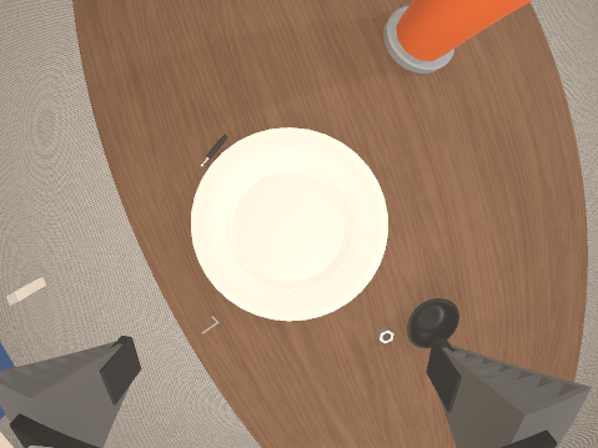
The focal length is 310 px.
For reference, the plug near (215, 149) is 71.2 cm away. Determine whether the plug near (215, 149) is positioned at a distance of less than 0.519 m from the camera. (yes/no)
no
